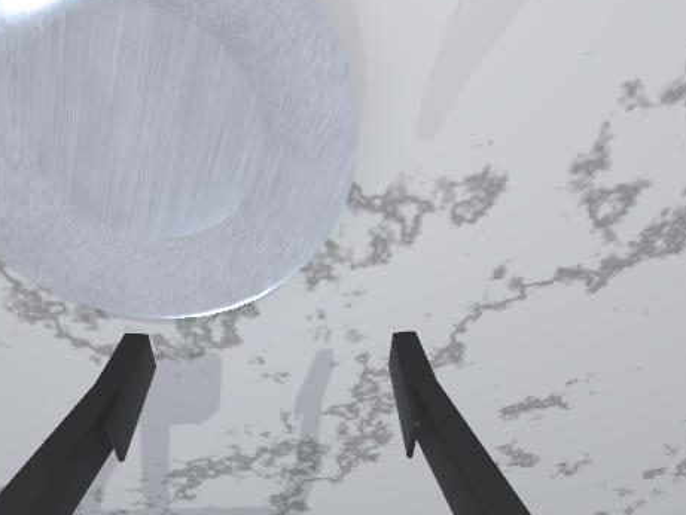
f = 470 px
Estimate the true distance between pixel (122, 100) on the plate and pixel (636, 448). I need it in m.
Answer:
0.344
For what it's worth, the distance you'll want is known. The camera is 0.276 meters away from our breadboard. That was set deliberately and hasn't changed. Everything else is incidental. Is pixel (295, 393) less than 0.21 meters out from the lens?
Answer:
no
